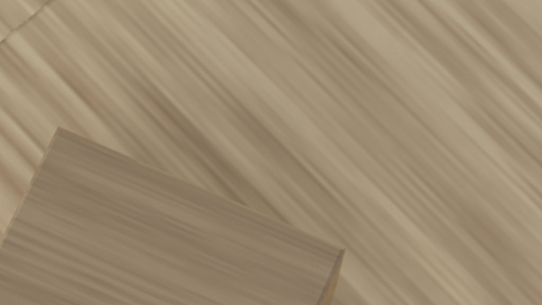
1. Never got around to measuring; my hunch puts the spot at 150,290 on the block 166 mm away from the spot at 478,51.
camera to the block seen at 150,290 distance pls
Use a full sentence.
Relative to the camera, the block seen at 150,290 sits at a depth of 463 mm.
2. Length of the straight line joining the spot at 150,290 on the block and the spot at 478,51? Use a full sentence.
The distance from the spot at 150,290 on the block to the spot at 478,51 is 128 mm.
